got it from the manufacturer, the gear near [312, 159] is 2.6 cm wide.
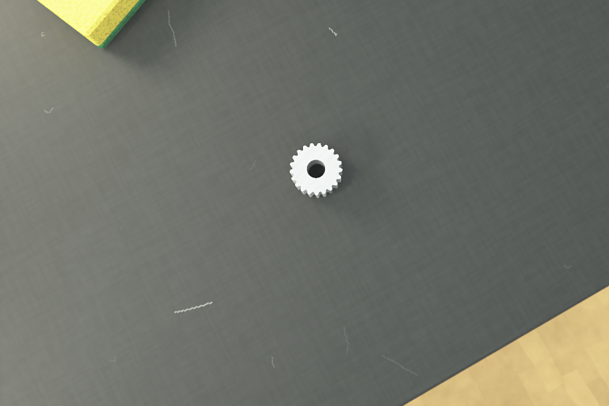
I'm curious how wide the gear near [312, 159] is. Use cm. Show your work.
True span ≈ 2.6 cm (from the question)
Answer: 2.6 cm
